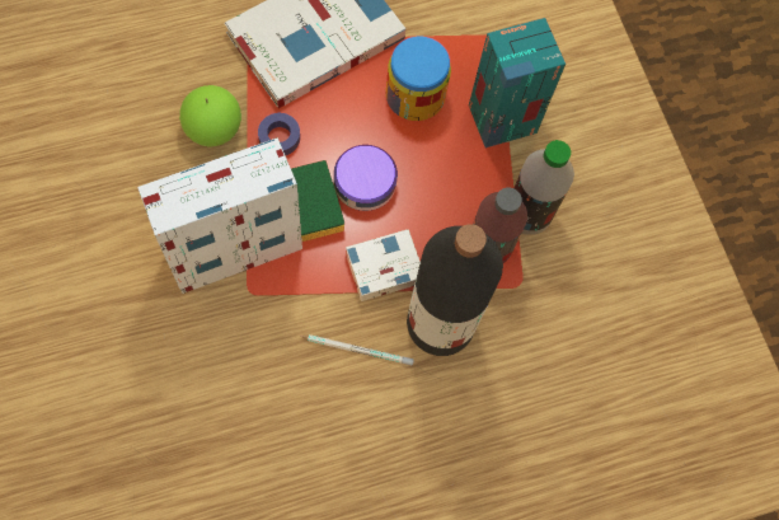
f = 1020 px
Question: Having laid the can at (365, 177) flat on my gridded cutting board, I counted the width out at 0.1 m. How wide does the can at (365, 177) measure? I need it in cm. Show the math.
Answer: Physical span ≈ 10.0 cm (from the question)
There's nothing to calculate: the width is 10.0 cm.
